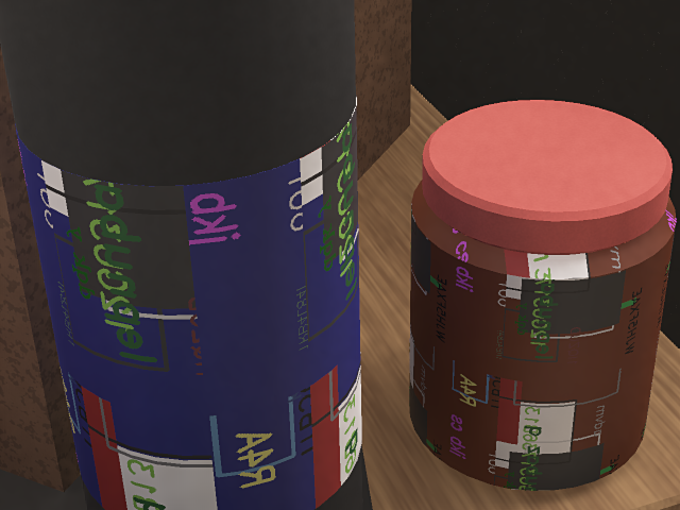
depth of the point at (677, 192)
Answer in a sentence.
The camera sees the point at (677, 192) at a depth of 86.5cm.
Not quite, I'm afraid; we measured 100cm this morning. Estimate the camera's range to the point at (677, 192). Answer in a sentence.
The camera is separated from the point at (677, 192) by 100cm.
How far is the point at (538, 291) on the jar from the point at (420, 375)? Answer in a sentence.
The vector from the point at (538, 291) on the jar to the point at (420, 375) has a length of 7.8cm.
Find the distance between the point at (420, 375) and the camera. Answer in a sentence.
Measured from the camera, the point at (420, 375) is 48.1cm away.
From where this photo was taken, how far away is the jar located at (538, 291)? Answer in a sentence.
The range from the camera to the jar located at (538, 291) is 42.1cm.
